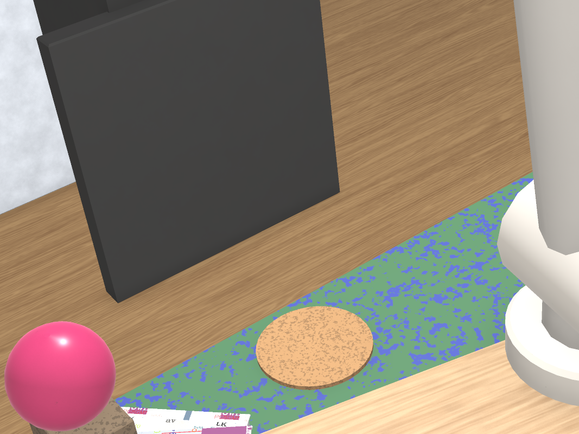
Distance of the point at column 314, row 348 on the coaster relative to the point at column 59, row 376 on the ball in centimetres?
32.1 centimetres.
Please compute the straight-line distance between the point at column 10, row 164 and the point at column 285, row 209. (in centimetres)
72 centimetres.
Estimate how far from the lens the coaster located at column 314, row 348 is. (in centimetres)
89.8 centimetres.
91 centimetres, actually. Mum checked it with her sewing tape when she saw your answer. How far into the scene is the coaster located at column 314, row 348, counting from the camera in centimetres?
91 centimetres.
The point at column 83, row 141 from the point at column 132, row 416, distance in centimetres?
142.2 centimetres.
